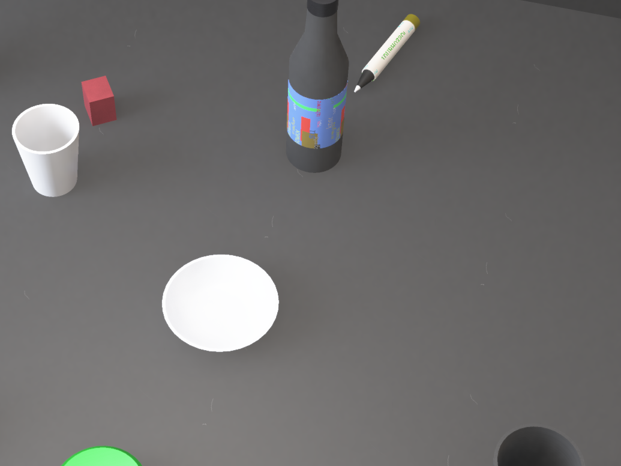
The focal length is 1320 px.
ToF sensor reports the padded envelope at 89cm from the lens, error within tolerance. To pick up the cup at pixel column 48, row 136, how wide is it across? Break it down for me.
Distance ≈ 133.5 cm
Edge pixels: (18, 150), (78, 150)
Span in the image = 78 - 18 = 60 px
Physical span = distance × span in the image / focal length = 133.5 × 60 / 1320 = 6.1 cm
